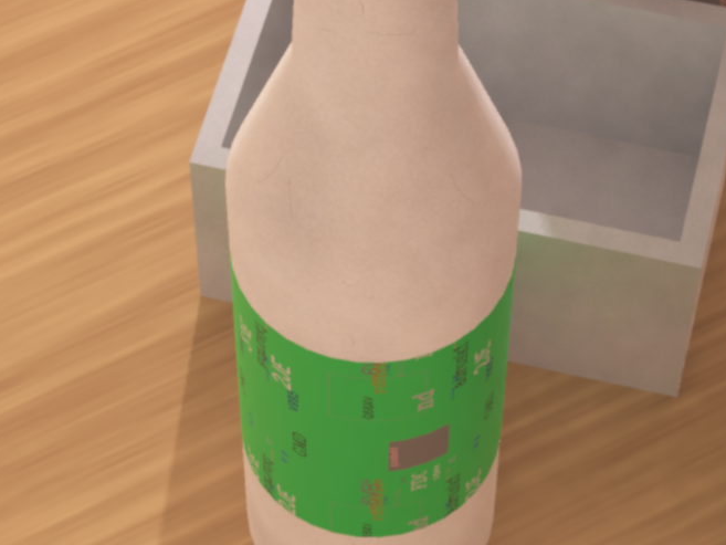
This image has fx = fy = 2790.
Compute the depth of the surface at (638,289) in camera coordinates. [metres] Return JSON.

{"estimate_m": 0.661}

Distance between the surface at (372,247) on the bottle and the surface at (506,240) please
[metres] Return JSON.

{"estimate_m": 0.033}

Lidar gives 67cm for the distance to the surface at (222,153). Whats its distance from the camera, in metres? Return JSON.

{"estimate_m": 0.67}

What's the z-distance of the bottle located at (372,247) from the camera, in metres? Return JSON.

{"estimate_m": 0.543}

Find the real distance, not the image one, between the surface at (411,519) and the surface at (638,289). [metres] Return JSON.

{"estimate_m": 0.084}

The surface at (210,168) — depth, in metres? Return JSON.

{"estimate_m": 0.669}

